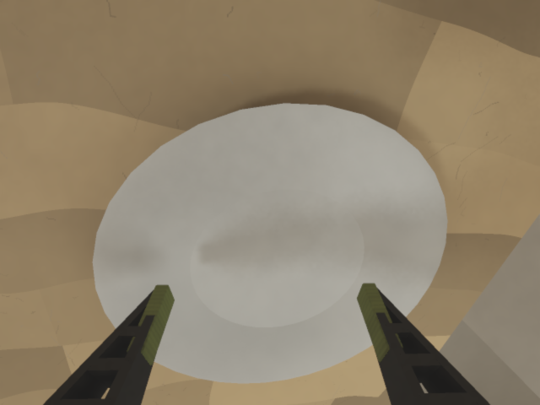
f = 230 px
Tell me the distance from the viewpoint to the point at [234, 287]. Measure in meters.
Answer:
0.127 m
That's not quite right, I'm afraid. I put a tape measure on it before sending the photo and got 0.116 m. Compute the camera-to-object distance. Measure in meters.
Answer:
0.116 m
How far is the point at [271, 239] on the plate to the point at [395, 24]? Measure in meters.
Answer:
0.092 m
